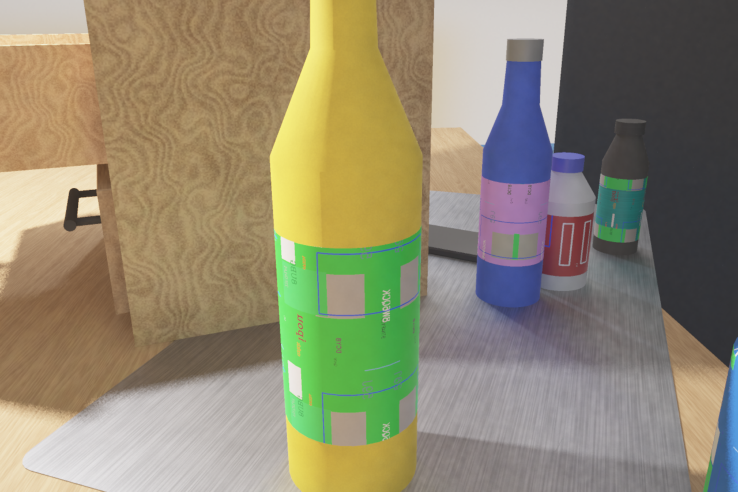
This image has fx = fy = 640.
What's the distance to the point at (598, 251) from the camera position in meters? 0.716 meters.
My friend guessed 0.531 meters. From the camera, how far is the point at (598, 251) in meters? 0.716 meters.
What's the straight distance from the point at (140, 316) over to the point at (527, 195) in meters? 0.334 meters.
